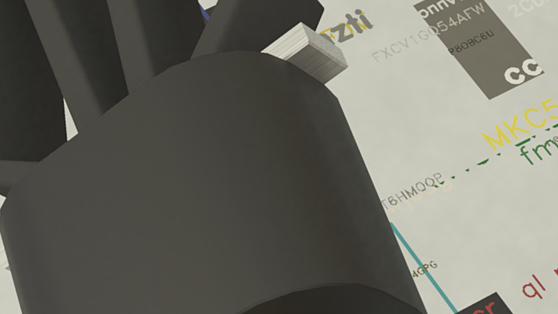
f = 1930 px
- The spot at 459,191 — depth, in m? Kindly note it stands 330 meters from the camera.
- That 330 meters doesn't fit this picture. I'd estimate 1.458 meters.
